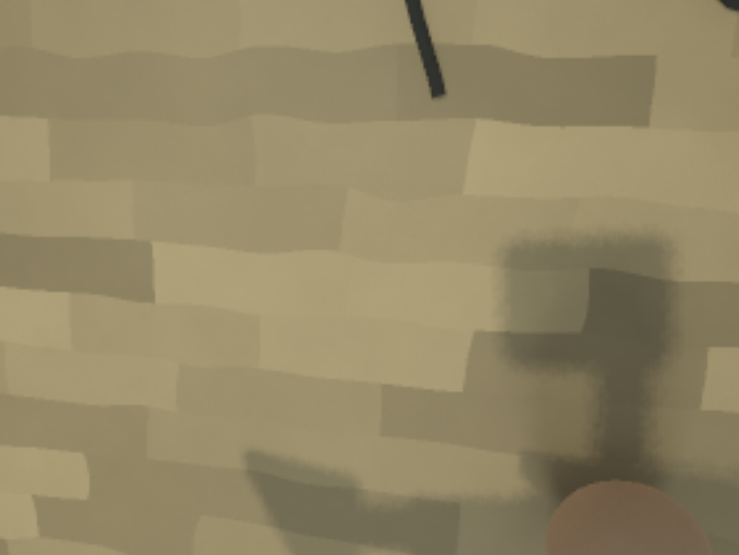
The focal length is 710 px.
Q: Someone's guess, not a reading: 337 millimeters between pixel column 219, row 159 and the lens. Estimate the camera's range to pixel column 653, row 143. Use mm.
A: Roughly 290 millimeters.
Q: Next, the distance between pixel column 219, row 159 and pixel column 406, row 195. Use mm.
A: About 79 millimeters apart.
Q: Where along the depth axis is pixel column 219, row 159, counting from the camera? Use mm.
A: Approximately 295 millimeters.
